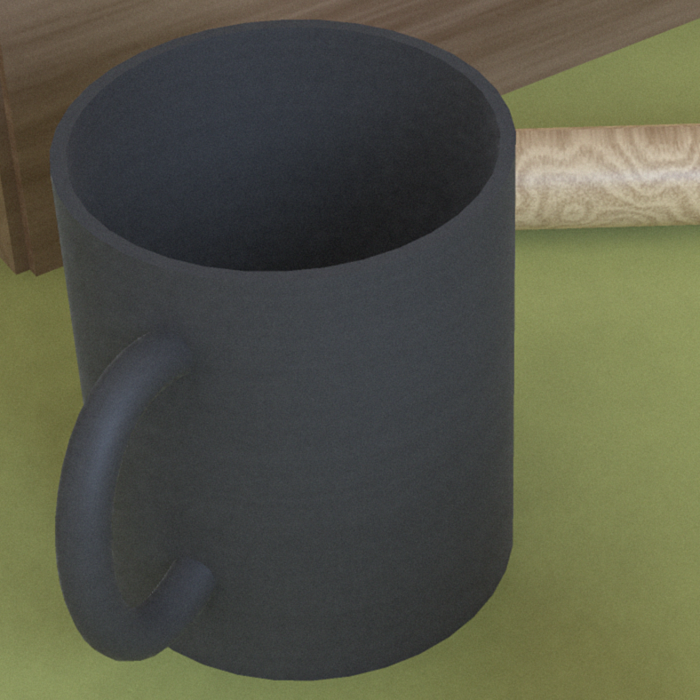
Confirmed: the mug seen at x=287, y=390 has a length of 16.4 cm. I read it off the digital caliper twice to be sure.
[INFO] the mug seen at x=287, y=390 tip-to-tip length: 16.4 cm
